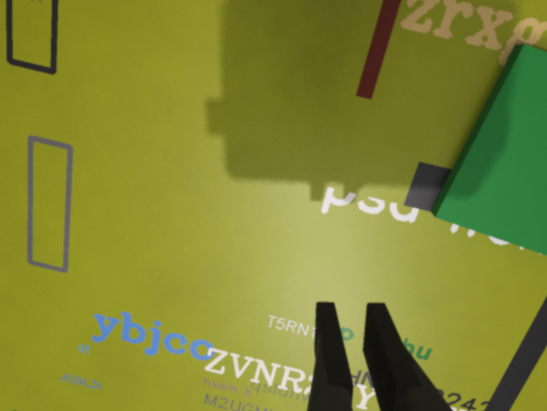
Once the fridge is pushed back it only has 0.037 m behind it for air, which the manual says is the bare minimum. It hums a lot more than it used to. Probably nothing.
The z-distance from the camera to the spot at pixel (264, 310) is 0.214 m.
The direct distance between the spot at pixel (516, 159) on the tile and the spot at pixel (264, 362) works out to 0.158 m.
